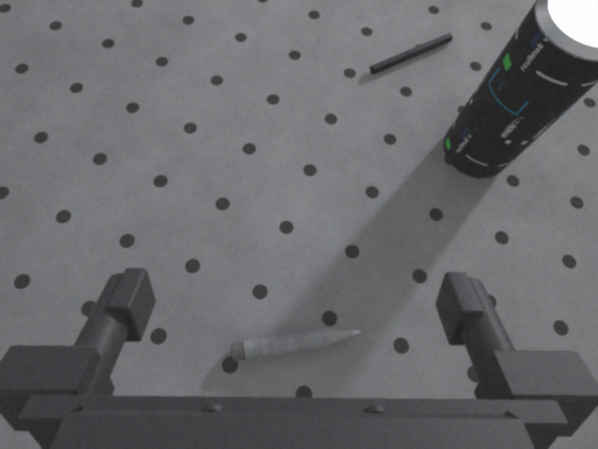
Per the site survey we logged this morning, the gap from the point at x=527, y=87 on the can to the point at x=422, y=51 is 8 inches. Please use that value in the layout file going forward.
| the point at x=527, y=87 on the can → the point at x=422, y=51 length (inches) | 8 |
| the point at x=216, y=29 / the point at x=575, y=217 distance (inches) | 18 |
